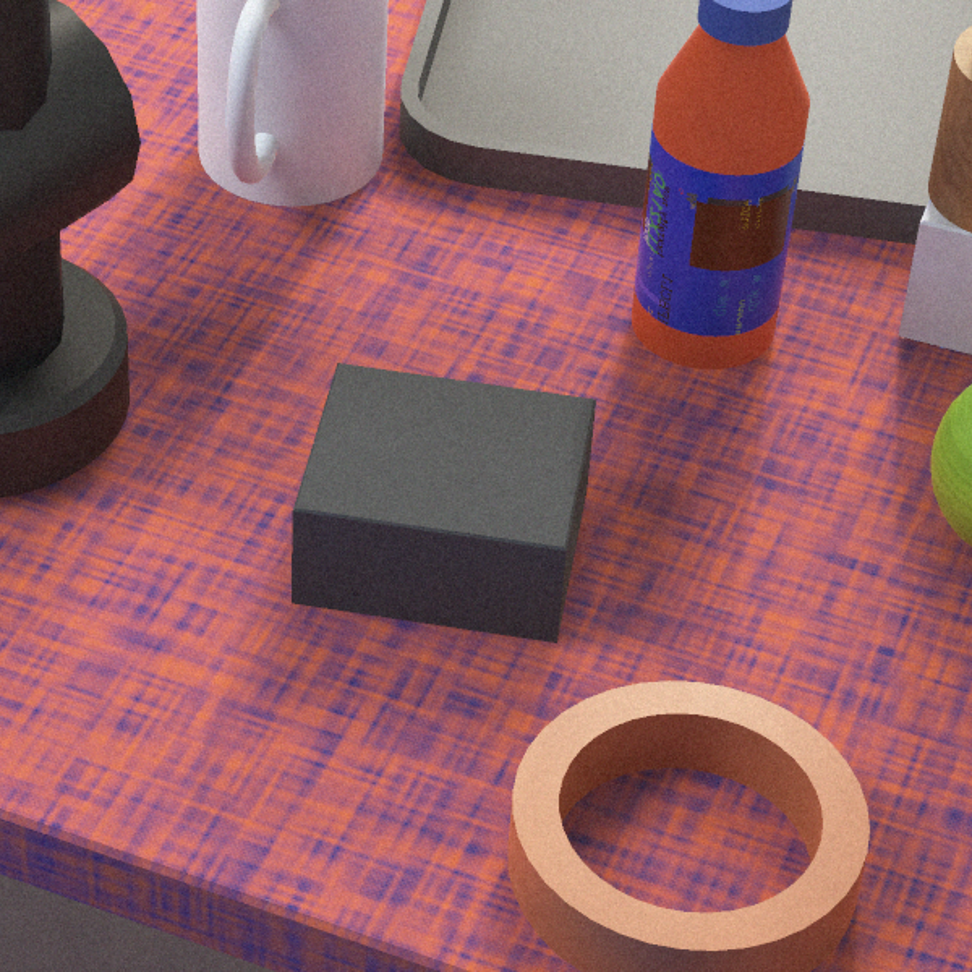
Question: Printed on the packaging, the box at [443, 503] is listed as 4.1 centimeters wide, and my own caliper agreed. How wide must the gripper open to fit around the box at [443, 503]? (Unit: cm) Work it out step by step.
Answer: Physical span = 4.1 cm (from the question)
There's nothing to calculate: the width is 4.1 cm.
